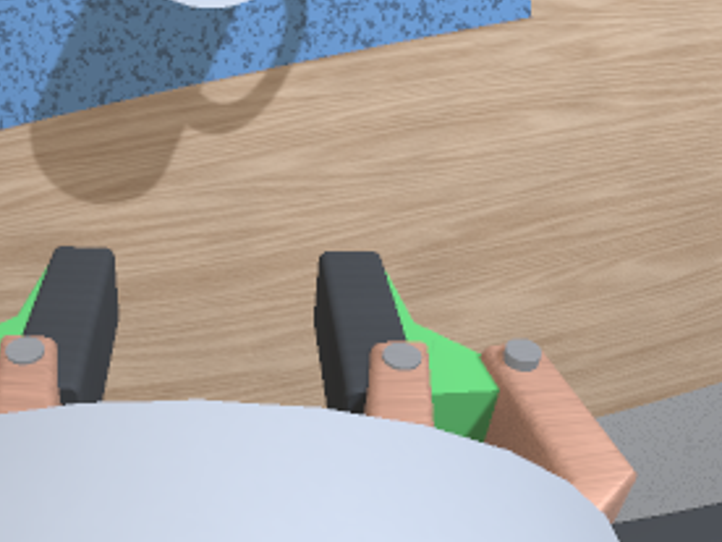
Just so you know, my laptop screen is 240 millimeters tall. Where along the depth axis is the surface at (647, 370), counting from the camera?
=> 570 millimeters.
